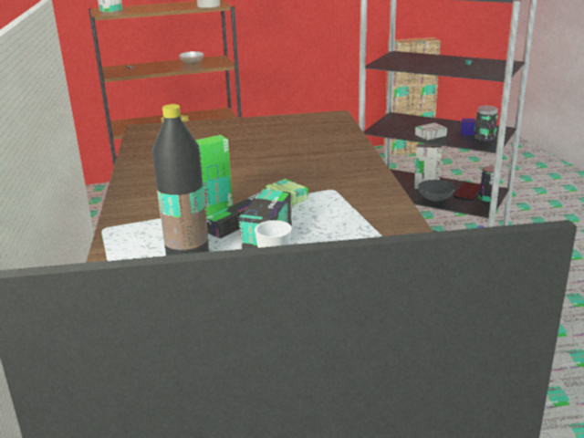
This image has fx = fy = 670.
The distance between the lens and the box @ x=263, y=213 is 134 centimeters.
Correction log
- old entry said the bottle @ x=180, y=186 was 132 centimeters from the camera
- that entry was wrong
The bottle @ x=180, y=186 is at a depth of 123 centimeters.
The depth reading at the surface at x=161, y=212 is 128 centimeters.
